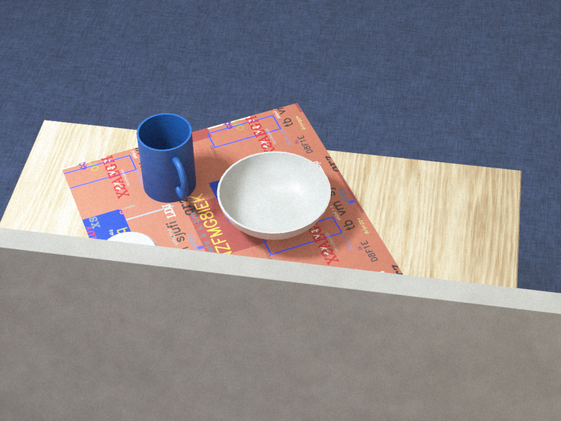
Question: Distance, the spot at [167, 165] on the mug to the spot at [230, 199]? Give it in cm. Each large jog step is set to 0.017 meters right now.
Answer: About 10.7 centimetres

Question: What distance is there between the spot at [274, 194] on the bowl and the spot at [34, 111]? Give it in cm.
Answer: About 126.8 centimetres

